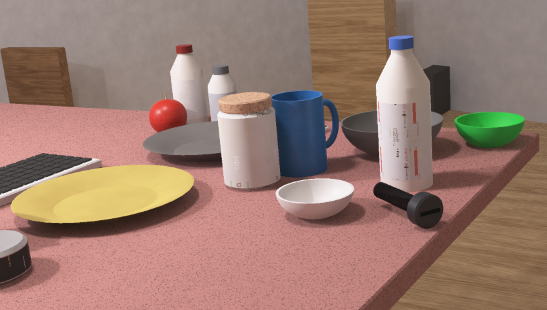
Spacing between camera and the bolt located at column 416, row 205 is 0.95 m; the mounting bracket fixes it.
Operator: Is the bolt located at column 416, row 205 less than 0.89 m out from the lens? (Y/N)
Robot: N
